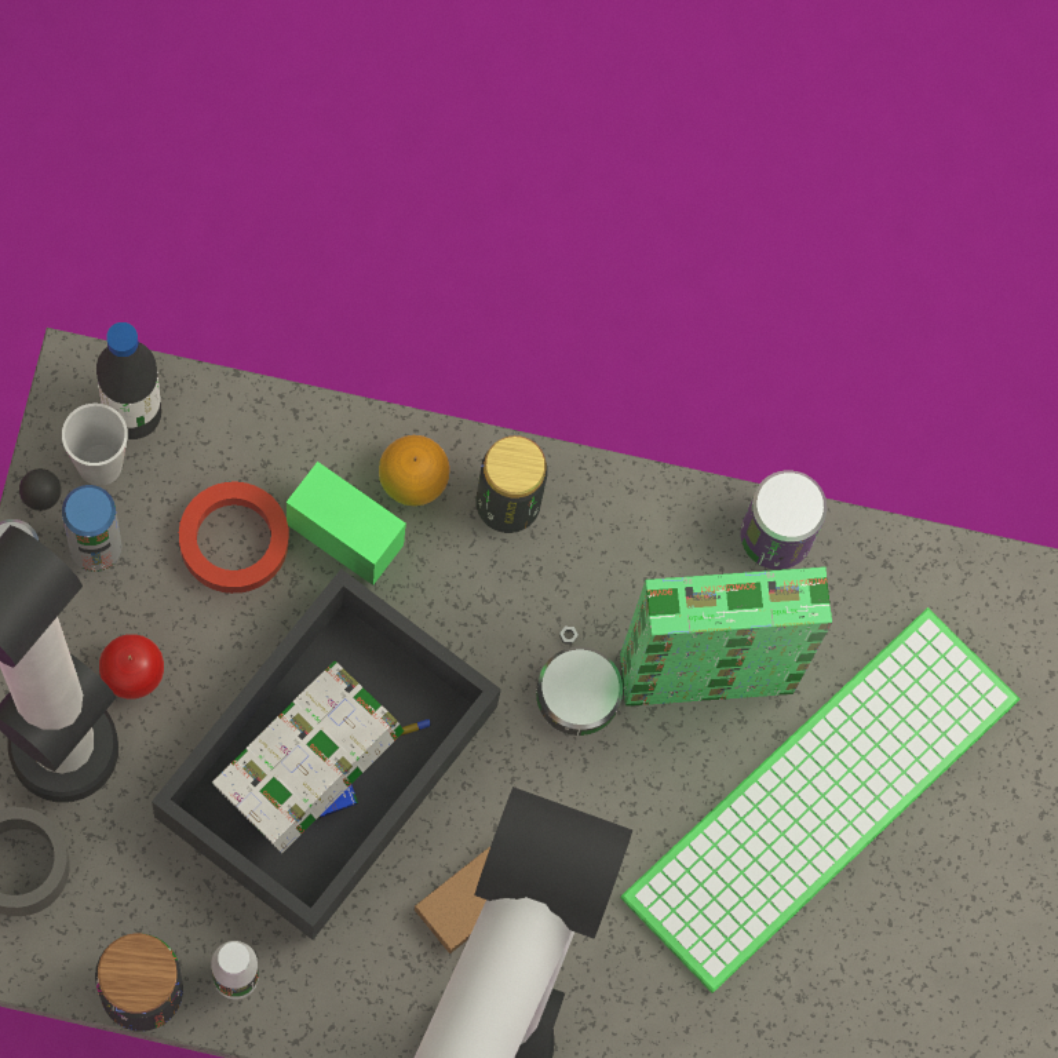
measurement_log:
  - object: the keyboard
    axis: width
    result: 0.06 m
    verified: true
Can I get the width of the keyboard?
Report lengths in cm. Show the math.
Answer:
Real size ≈ 6.0 cm (from the question)
There's nothing to calculate: the width is 6.0 cm.
